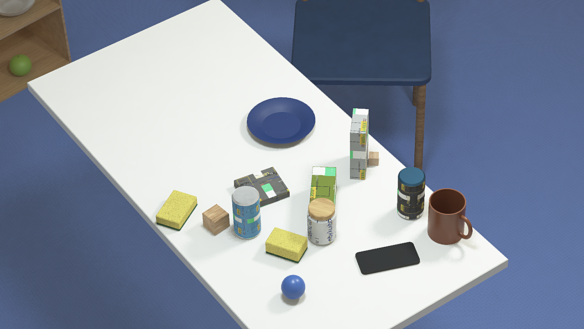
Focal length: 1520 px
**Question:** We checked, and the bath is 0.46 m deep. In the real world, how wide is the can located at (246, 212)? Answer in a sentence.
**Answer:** In reality, the can located at (246, 212) is 0.06 m wide.

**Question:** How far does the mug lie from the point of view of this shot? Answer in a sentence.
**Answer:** The camera depth at the mug is 3.57 m.

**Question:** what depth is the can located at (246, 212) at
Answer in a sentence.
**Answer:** In camera coordinates, the can located at (246, 212) has a depth of 3.6 m.

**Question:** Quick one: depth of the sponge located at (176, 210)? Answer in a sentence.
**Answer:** The sponge located at (176, 210) has a depth from the camera of 3.7 m.

